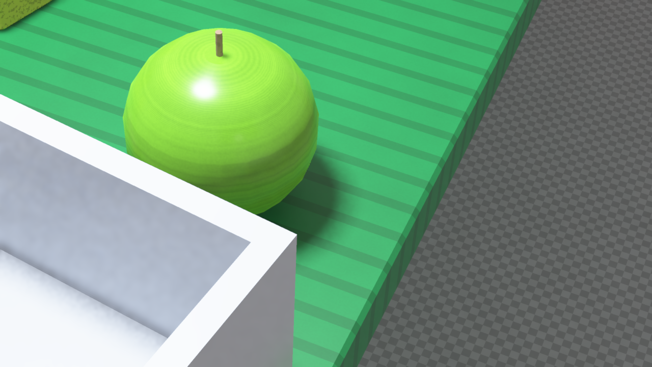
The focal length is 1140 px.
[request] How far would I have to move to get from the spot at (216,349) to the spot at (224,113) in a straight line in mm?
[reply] 104
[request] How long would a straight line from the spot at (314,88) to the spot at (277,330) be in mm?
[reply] 166
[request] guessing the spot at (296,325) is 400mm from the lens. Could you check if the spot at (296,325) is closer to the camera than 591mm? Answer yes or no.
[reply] yes
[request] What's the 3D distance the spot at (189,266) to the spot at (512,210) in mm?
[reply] 1184
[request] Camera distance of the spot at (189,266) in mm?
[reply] 359
